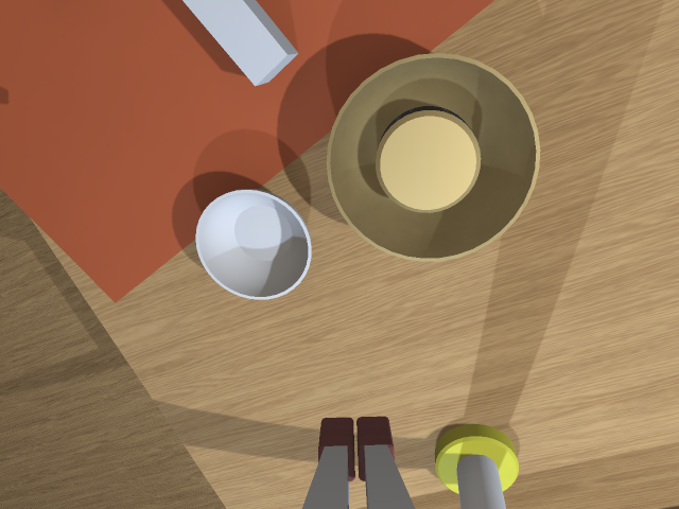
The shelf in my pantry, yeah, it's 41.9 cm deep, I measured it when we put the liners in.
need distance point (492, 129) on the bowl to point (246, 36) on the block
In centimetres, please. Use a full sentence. As the crow flies, point (492, 129) on the bowl to point (246, 36) on the block is 21.1 cm.
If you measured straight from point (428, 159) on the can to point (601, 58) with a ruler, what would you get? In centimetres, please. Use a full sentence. The distance from point (428, 159) on the can to point (601, 58) is 15.8 cm.
